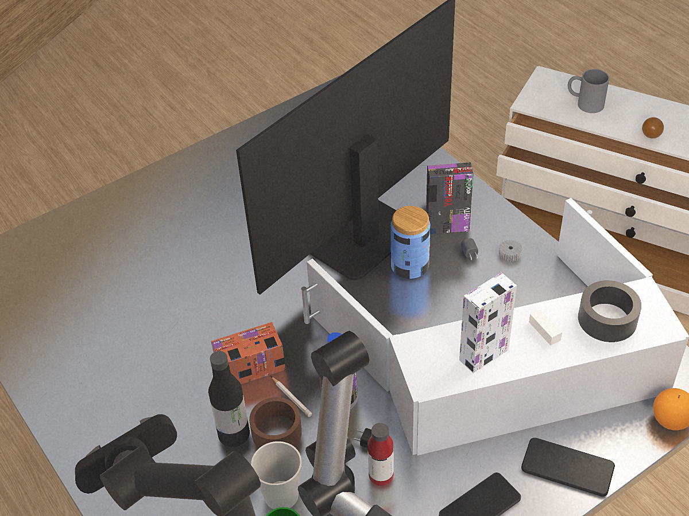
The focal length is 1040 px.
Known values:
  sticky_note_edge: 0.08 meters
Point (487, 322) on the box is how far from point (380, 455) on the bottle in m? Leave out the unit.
0.3
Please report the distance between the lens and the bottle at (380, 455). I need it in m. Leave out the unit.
1.8
